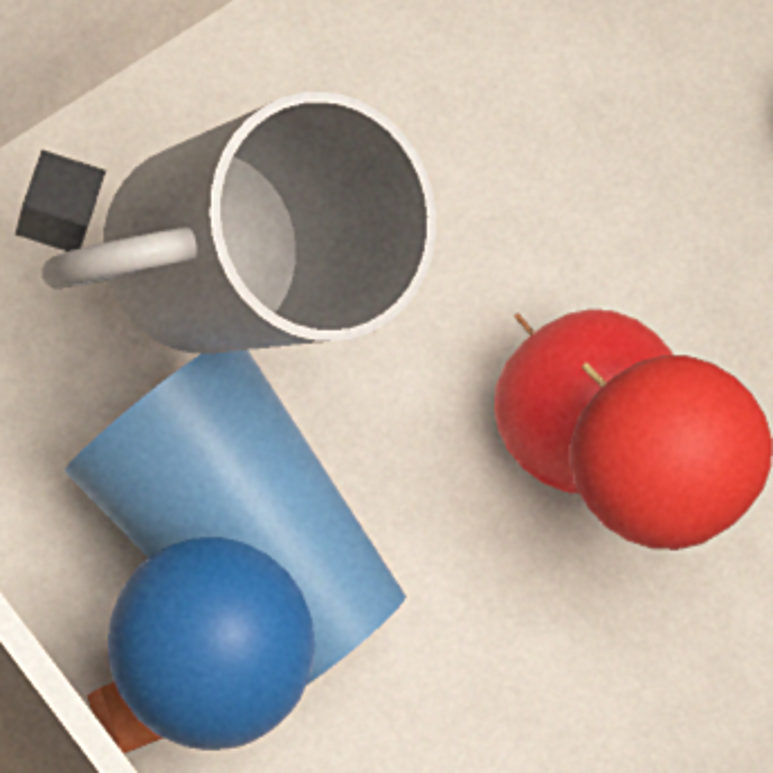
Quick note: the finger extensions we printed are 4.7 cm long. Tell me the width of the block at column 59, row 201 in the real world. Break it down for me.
Depth ~ 50.6 cm
Edges: (28, 192), (90, 212)
Apparent size = sqrt((90 - 28)**2 + (212 - 192)**2) = 65 px
Focal length ~ 1630 px
Real size = depth * apparent size / focal length = 50.6 * 65 / 1630 = 2.0 cm
